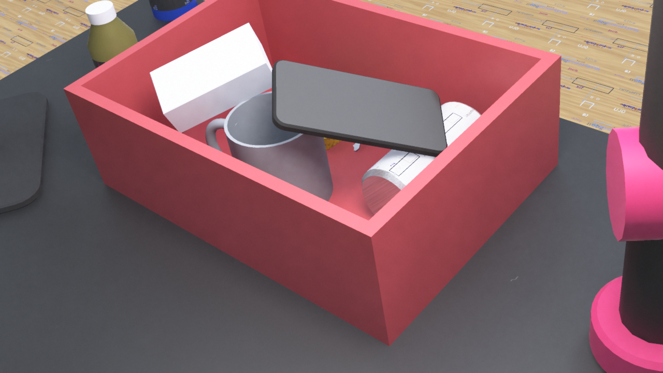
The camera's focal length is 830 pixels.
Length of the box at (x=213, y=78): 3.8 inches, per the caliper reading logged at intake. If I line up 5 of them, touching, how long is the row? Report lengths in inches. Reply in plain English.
That would be 19 inches.
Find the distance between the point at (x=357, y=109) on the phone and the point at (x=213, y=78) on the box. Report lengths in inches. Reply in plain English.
The segment joining the point at (x=357, y=109) on the phone and the point at (x=213, y=78) on the box has a length of 5 inches.
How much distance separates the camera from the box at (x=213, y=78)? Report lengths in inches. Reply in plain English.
The range from the camera to the box at (x=213, y=78) is 26.9 inches.
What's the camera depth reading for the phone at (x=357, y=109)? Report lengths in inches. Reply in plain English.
The z-distance from the camera to the phone at (x=357, y=109) is 25.4 inches.
